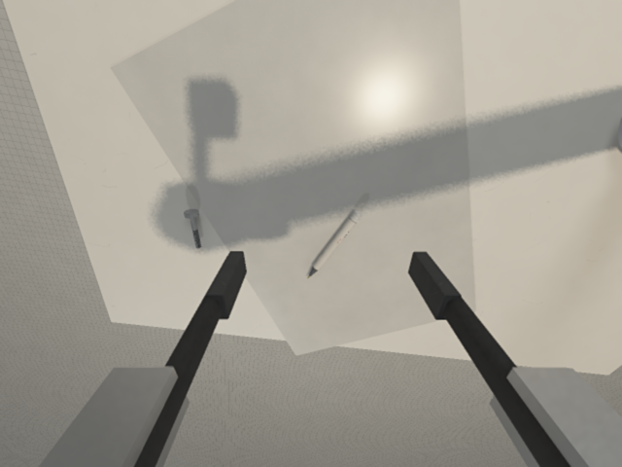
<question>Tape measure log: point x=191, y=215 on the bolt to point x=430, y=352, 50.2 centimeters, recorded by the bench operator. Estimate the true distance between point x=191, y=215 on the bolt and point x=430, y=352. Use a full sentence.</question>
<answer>The direct distance between point x=191, y=215 on the bolt and point x=430, y=352 works out to 50.2 centimeters.</answer>
